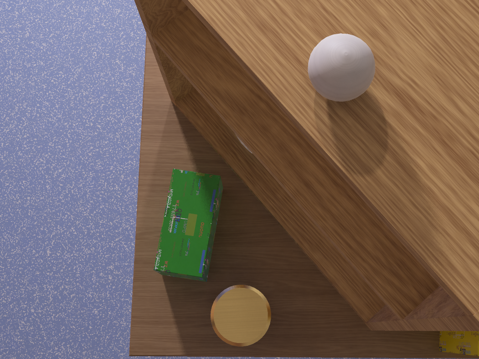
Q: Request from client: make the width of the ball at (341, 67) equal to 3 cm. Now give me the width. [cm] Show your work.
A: Distance ≈ 44.4 cm
Edges: (308, 67), (374, 67)
Size in pixels = 374 - 308 = 66 px
Focal length ≈ 640 px
Real size = distance · size in pixels / focal length = 44.4 · 66 / 640 = 4.6 cm
